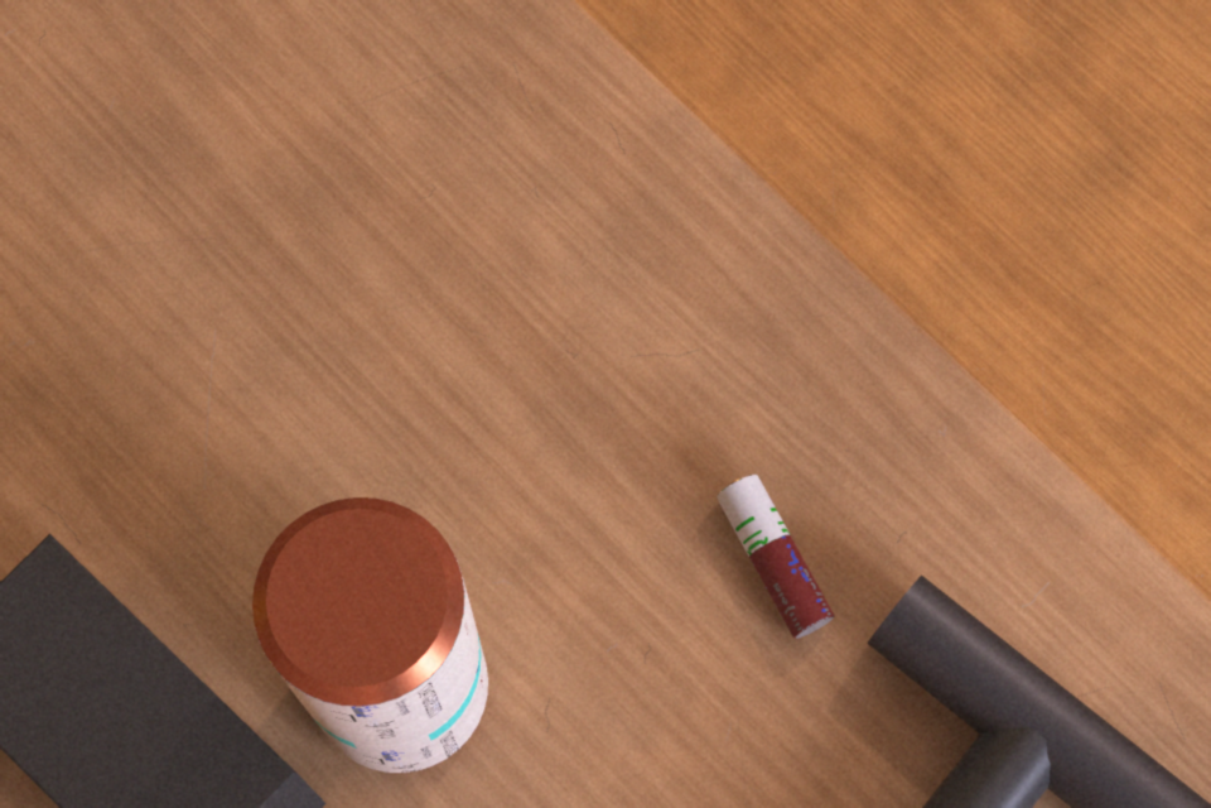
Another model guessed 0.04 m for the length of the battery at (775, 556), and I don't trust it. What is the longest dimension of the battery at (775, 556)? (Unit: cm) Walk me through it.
Depth ≈ 69.7 cm
Edge pixels: (734, 482), (815, 629)
Span in pixels = sqrt((815 - 734)^2 + (629 - 482)^2) = 168 px
Focal length ≈ 2300 px
Physical span = depth * span in pixels / focal length = 69.7 * 168 / 2300 = 5.1 cm
